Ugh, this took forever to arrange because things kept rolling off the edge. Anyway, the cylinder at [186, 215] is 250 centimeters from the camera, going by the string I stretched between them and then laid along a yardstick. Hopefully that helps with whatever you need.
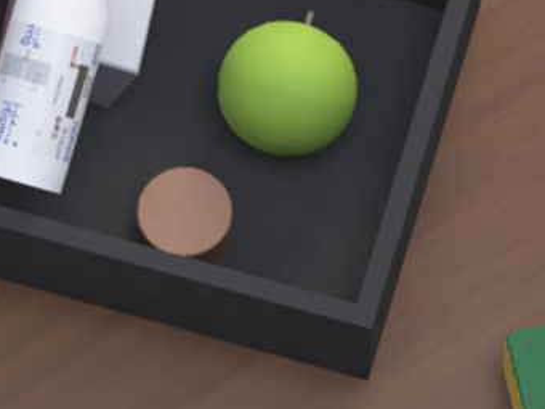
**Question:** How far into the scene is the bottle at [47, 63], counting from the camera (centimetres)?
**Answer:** Depth: 243 centimeters.

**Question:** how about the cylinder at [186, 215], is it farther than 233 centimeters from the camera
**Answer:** yes

